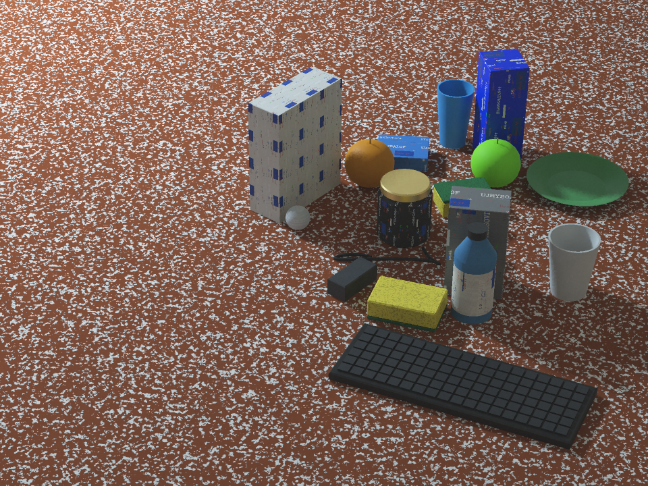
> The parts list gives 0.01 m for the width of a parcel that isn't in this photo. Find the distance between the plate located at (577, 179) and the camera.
~2.76 m
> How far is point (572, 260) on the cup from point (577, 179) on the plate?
~0.37 m
